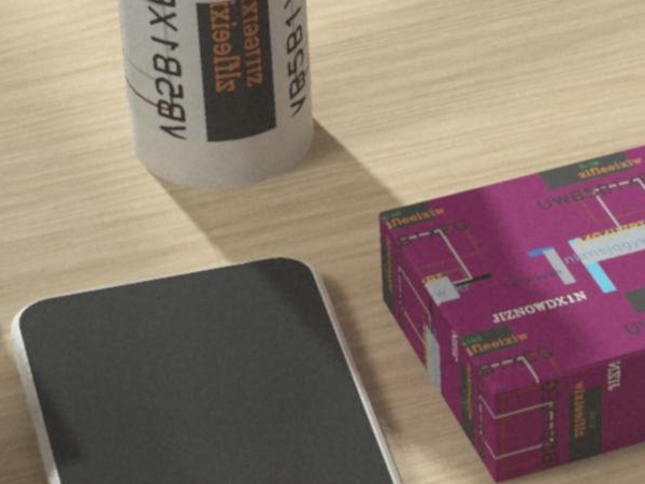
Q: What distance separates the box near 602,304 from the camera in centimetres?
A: 76.2 centimetres
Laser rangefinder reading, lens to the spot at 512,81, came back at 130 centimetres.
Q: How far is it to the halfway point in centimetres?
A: 65 centimetres
